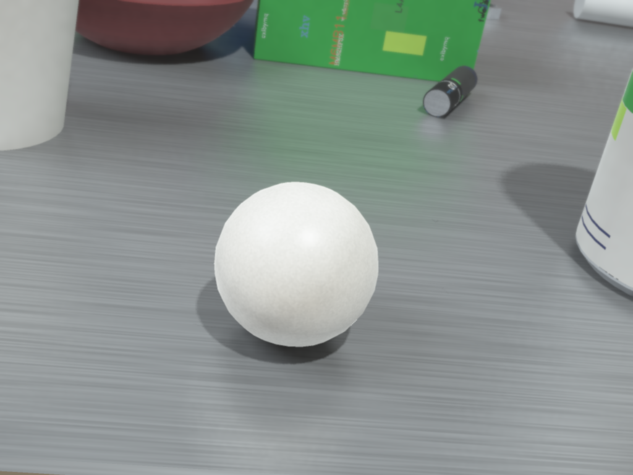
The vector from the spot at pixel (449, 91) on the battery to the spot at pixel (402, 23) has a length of 59 mm.
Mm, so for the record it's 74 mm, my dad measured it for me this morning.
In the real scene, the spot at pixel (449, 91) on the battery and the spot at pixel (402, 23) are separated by 74 mm, point to point.
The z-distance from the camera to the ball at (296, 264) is 234 mm.
